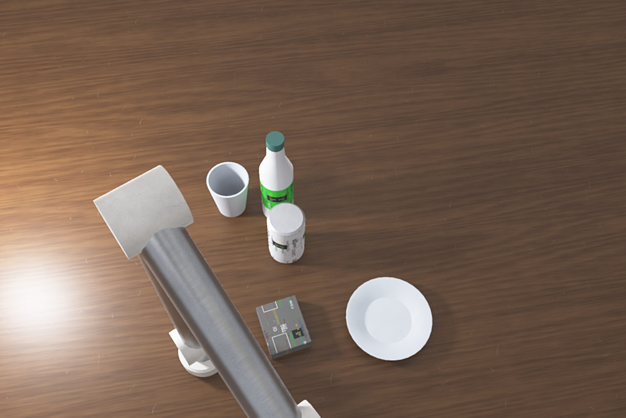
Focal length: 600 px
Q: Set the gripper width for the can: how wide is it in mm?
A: 62
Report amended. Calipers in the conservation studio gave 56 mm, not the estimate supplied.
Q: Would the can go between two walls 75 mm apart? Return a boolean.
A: True
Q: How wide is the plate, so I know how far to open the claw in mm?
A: 136
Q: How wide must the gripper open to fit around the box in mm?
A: 66
